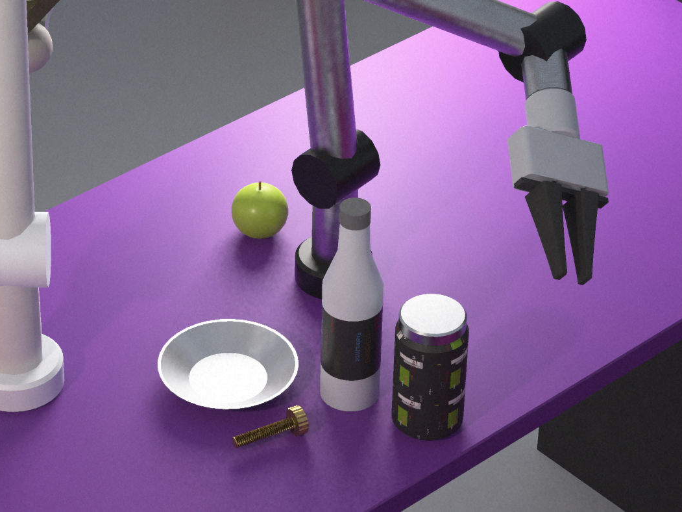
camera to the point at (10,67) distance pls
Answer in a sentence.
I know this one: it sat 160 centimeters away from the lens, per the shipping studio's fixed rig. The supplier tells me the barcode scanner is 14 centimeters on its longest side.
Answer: No need to estimate: it's 160 centimeters.
